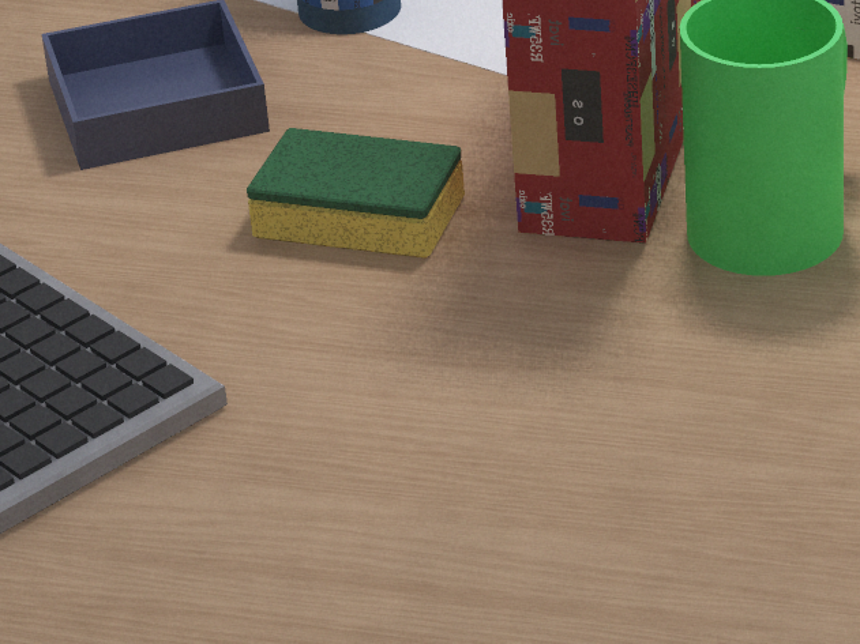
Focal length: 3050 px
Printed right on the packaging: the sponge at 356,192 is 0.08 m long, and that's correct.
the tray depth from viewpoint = 1.29 m
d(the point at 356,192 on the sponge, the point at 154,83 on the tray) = 0.16 m
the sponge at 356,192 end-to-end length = 0.08 m
